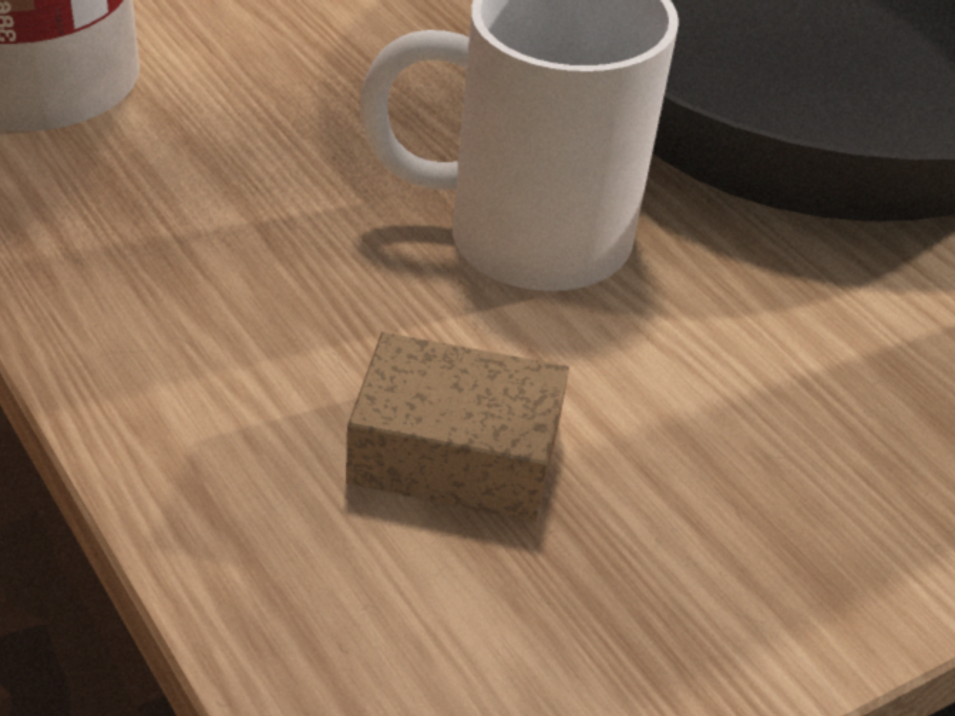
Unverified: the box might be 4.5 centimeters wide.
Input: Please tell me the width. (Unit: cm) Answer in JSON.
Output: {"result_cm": 6.2}
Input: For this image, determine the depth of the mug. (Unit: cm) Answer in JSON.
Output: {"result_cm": 48.3}
